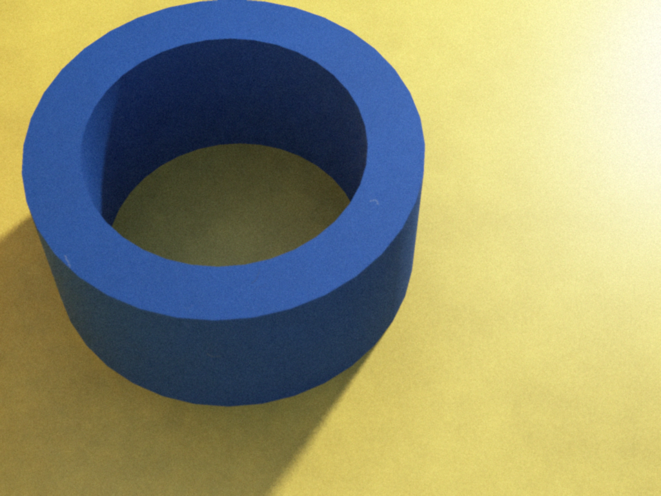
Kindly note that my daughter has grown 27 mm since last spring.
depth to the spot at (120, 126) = 343 mm
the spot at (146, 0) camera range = 412 mm
